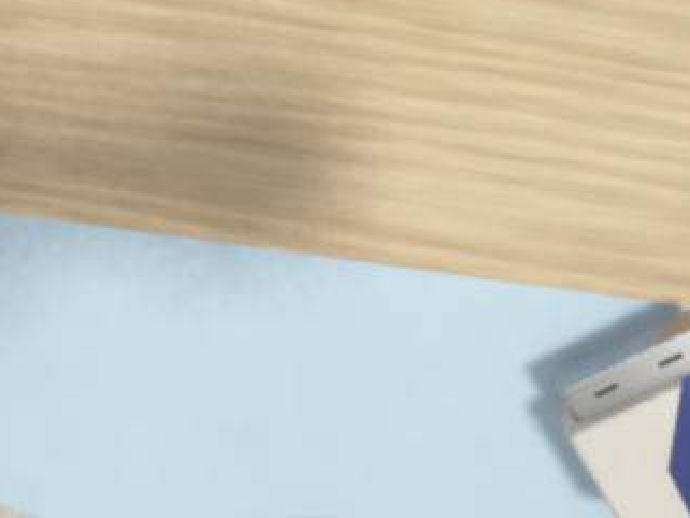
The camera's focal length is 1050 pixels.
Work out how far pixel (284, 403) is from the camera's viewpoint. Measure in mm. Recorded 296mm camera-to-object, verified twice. 296mm
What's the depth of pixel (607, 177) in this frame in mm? 267mm
